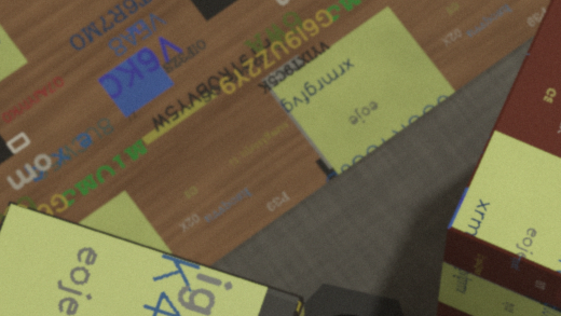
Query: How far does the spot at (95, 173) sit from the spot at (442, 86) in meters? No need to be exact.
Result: 0.19 meters.
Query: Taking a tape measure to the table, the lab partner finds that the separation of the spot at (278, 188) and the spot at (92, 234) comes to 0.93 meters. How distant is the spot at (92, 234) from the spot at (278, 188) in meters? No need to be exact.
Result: 0.93 meters.
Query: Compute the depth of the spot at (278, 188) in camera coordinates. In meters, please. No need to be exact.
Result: 1.68 meters.
